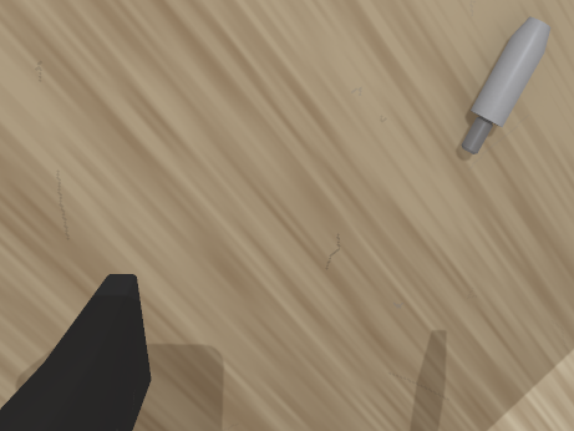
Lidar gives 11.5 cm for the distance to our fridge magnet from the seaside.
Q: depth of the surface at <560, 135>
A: It's roughly 21.8 cm from the lens.
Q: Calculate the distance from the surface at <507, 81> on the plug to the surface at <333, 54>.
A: approx 5.1 cm
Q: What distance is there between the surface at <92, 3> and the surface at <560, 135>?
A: roughly 14.3 cm
